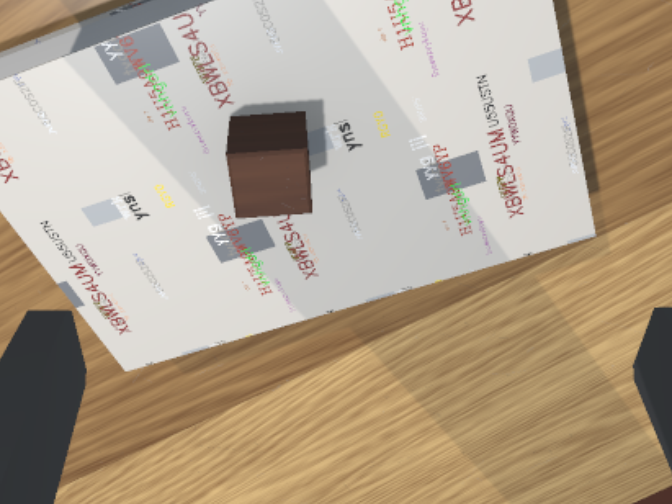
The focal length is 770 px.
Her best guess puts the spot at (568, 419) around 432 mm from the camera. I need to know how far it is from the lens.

407 mm.

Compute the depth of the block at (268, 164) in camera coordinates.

232 mm.

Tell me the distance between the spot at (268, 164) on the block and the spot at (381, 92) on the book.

45 mm.

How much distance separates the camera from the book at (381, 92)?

246 mm.

